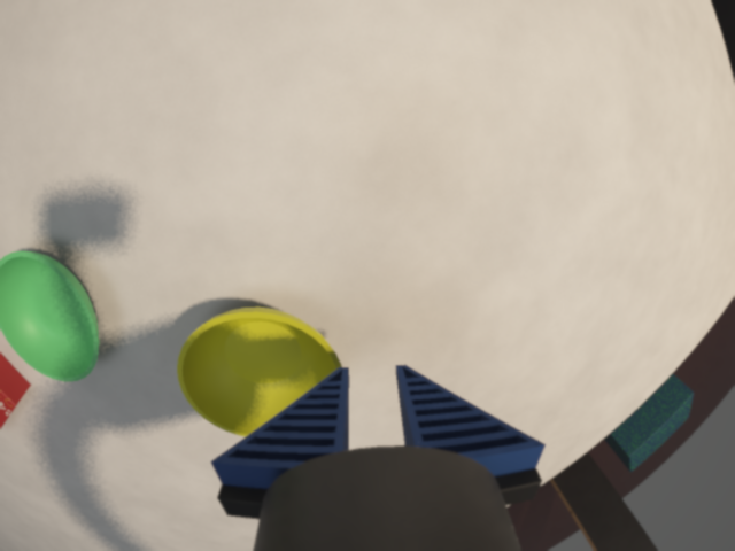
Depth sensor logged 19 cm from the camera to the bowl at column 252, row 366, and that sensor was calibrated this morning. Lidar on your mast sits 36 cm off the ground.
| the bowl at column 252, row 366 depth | 19 cm. |
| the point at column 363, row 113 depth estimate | 15 cm. |
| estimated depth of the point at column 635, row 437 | 89 cm. |
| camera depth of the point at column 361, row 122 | 15 cm. |
